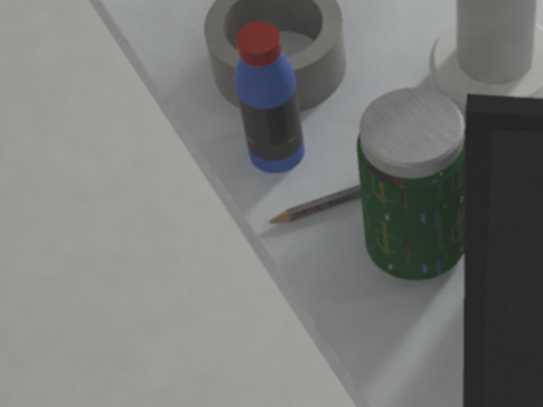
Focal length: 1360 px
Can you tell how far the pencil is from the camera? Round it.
Approximately 98 centimetres
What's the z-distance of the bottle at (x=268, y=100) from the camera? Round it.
Approximately 95 centimetres
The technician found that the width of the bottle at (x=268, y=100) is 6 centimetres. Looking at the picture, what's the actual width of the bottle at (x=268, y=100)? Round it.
6 centimetres
